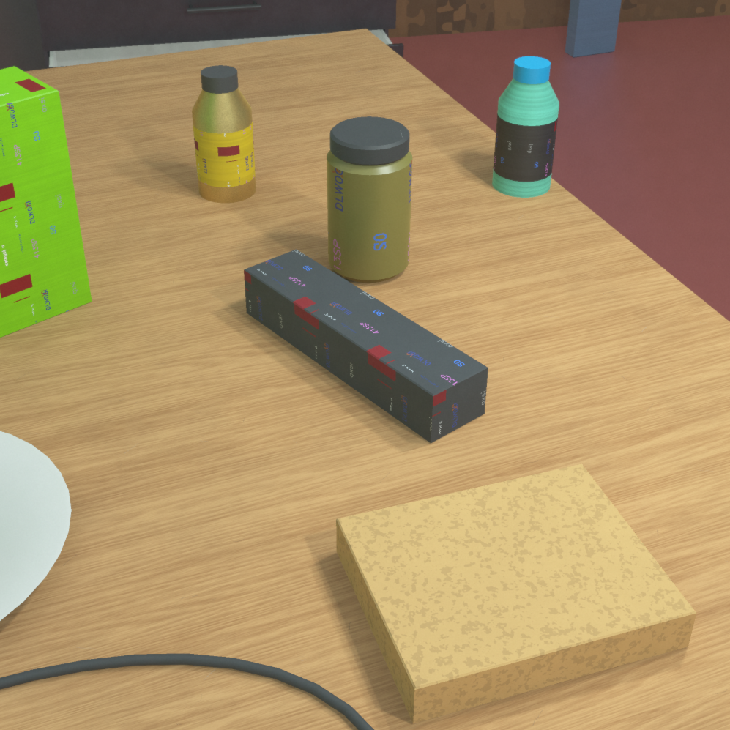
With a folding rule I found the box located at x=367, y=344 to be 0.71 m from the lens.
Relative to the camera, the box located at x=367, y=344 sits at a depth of 0.71 m.
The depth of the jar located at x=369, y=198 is 0.8 m.
